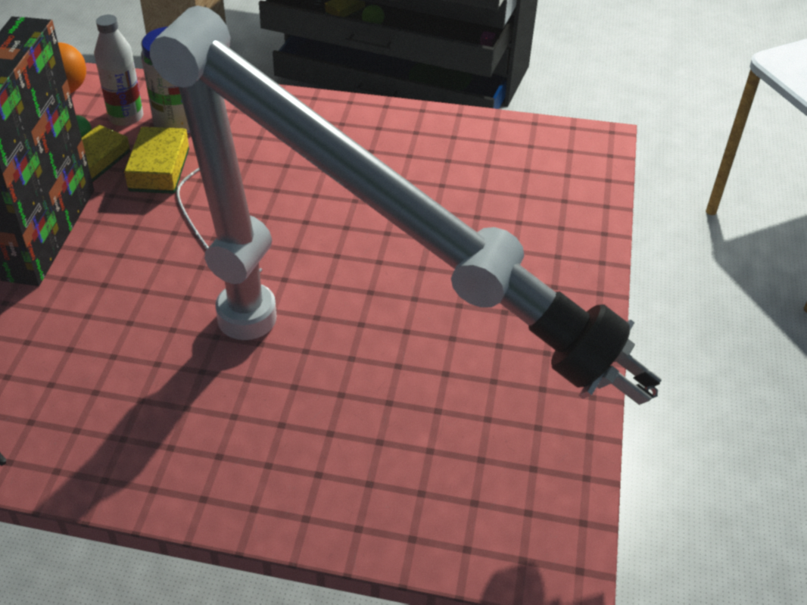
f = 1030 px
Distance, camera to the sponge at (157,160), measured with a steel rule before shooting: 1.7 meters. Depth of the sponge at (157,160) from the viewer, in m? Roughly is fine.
1.7 meters
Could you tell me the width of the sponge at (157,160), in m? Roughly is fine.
0.1 meters
